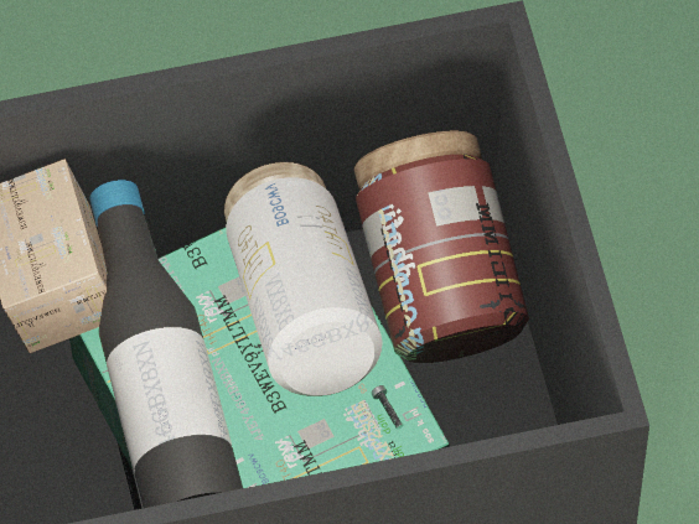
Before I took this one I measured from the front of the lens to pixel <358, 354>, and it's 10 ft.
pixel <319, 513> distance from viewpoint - 10 ft
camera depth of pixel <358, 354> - 10 ft
